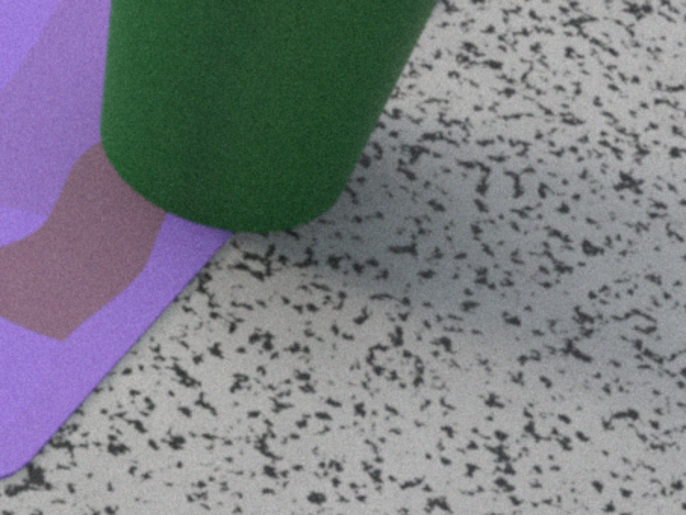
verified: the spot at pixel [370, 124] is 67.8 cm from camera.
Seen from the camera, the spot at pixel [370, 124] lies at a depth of 67.8 cm.
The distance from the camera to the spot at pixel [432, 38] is 73.8 cm.
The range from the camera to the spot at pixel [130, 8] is 66.2 cm.
